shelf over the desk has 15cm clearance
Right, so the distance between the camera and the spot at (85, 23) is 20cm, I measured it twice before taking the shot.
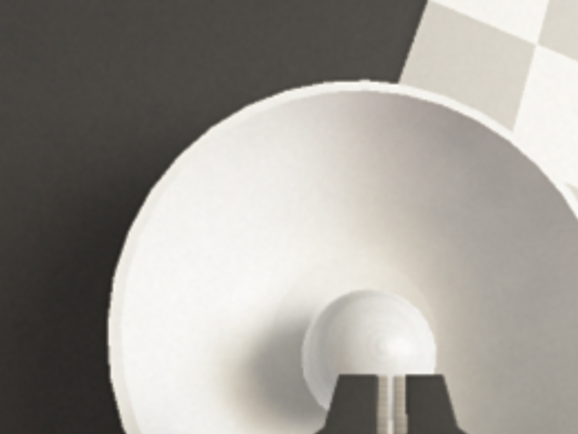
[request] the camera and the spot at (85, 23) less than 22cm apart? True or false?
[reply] True.
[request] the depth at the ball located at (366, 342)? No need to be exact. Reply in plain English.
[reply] Relative to the camera, the ball located at (366, 342) sits at a depth of 14cm.
